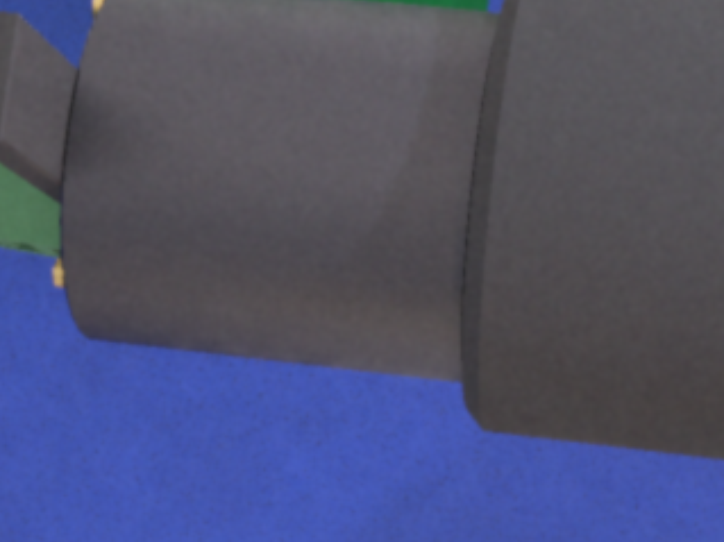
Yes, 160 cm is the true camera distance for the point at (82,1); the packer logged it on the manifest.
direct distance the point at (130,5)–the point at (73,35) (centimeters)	128.6
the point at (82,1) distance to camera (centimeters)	160
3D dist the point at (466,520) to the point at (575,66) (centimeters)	98.7
